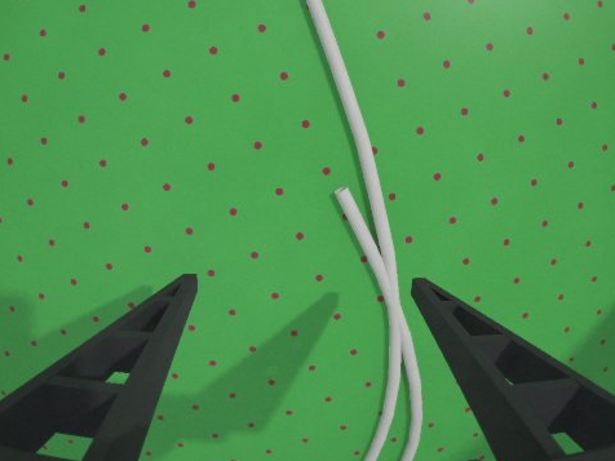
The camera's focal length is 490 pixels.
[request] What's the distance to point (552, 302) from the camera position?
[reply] I'd say 0.23 m.
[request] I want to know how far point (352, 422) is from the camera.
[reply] Estimated at 0.24 m.
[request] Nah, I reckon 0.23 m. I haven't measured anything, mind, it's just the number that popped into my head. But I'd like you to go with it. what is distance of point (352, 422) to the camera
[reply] About 0.24 m.
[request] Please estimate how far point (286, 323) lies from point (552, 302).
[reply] roughly 0.13 m
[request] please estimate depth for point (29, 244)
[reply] I'd say 0.21 m.
